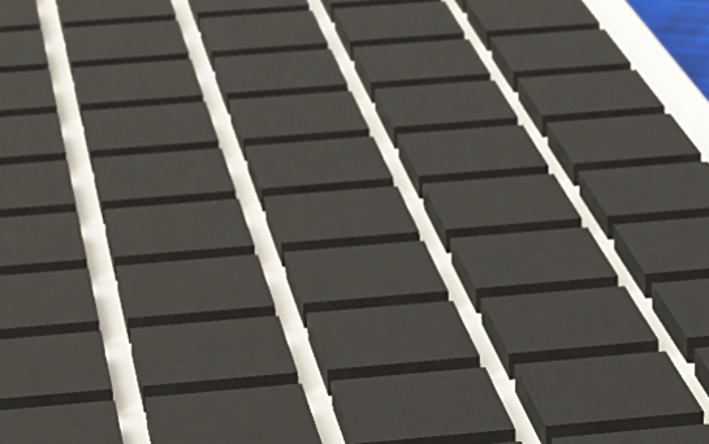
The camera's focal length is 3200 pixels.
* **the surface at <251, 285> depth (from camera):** 352 mm
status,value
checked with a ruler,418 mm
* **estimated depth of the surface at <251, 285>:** 418 mm
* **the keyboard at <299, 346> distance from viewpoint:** 407 mm
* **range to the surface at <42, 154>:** 471 mm
